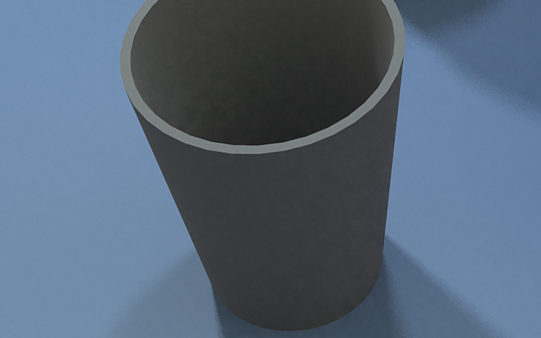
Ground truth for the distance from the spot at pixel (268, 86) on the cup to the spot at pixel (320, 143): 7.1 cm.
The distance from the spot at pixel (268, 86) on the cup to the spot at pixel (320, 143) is 7.1 cm.
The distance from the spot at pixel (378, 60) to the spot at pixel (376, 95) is 3.5 cm.
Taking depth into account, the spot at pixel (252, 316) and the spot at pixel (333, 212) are 5.3 cm apart.
